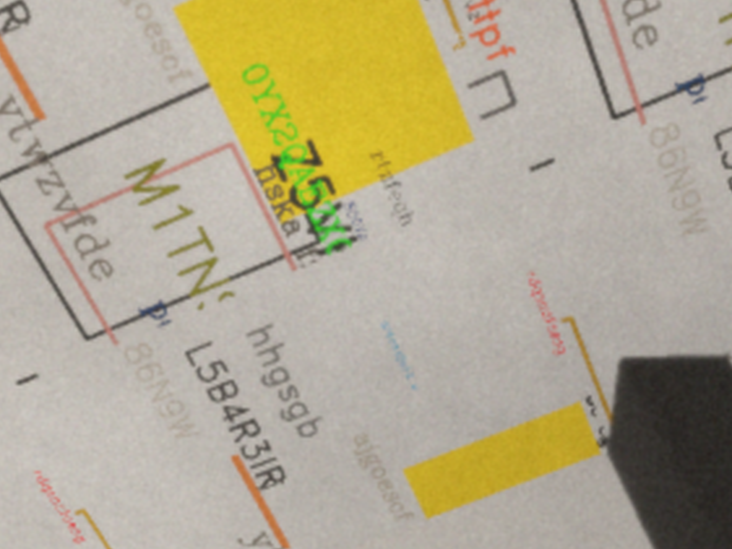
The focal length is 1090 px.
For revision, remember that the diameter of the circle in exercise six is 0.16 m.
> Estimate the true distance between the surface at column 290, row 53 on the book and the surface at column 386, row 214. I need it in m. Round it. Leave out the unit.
0.03
